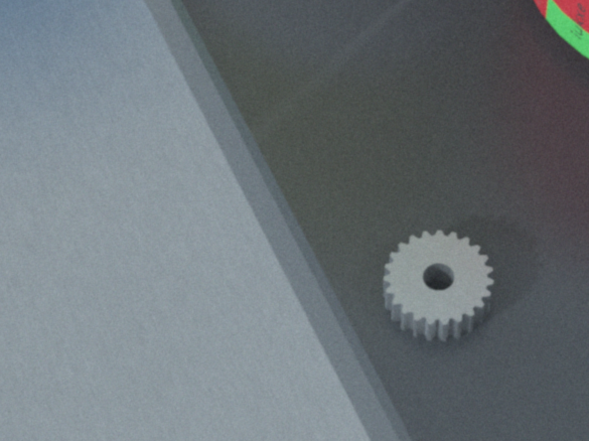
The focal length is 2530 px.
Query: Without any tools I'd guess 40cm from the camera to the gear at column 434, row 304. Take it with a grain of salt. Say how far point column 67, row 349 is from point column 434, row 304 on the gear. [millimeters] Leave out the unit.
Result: 789
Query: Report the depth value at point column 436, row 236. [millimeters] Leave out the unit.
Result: 559
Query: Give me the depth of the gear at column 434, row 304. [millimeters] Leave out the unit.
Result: 550
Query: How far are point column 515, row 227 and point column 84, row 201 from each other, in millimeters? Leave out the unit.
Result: 819
